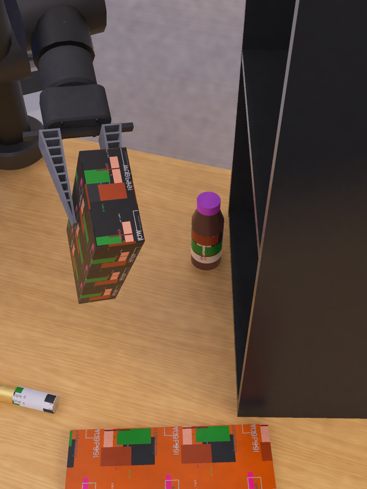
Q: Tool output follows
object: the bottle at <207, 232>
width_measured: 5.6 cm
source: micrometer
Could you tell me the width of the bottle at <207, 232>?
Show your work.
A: Physical size ≈ 5.6 cm (as stated)
So the width is 5.6 cm.
